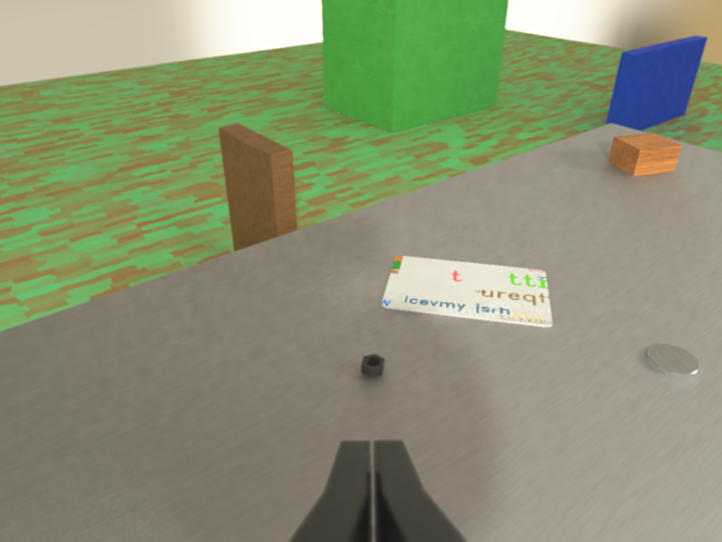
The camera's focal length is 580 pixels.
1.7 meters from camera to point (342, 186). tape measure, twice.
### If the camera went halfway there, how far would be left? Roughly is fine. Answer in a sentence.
Going by the figure you gave, it's 0.85 meters.

